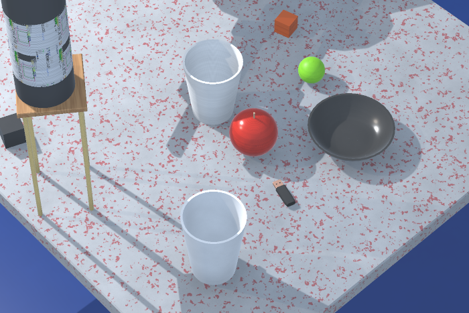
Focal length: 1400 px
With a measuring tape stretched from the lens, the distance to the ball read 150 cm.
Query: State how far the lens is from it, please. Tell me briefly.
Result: 150 cm from the camera.
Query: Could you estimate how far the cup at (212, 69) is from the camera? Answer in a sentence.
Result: It's 149 cm away.
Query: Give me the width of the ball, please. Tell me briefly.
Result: 3 cm
